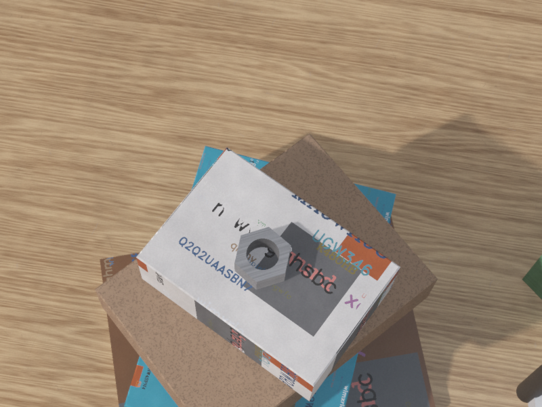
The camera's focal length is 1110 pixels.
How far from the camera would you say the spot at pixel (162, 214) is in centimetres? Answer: 72.4
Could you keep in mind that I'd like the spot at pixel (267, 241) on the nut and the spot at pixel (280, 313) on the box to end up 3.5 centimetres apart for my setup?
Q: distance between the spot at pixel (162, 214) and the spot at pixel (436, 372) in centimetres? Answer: 20.2
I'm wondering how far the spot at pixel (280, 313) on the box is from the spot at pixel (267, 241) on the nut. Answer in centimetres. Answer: 3.7
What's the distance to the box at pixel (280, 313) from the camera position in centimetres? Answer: 55.5
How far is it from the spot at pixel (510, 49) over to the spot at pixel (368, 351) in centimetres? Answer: 24.3
